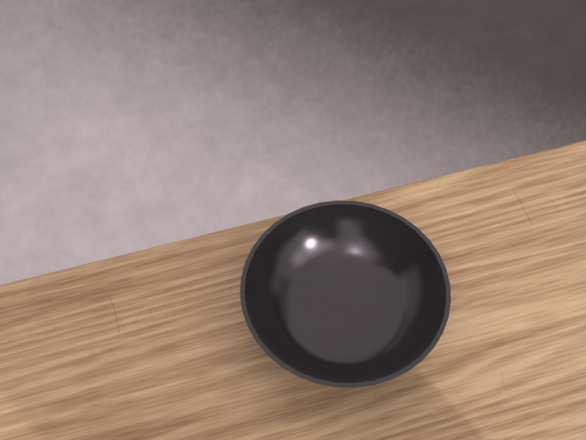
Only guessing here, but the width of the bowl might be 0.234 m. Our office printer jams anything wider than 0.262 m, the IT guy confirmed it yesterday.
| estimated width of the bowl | 0.135 m |
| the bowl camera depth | 0.69 m |
